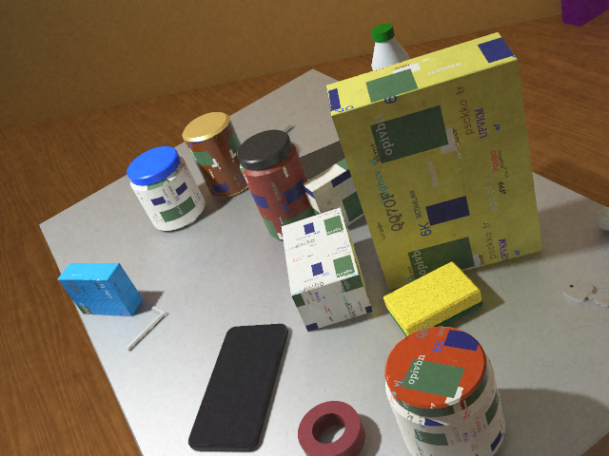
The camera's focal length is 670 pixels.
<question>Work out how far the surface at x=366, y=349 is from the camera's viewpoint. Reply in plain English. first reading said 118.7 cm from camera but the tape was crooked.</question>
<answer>In camera coordinates, the surface at x=366, y=349 has a depth of 70.5 cm.</answer>
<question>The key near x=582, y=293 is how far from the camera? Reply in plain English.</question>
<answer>Measured from the camera, the key near x=582, y=293 is 66.9 cm away.</answer>
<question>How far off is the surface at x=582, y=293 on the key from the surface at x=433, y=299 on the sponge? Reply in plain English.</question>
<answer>The distance from the surface at x=433, y=299 on the sponge to the surface at x=582, y=293 on the key is 14.6 cm.</answer>
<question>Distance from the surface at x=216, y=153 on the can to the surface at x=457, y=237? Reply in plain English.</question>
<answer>Measured in 3D, the distance from the surface at x=216, y=153 on the can to the surface at x=457, y=237 is 39.6 cm.</answer>
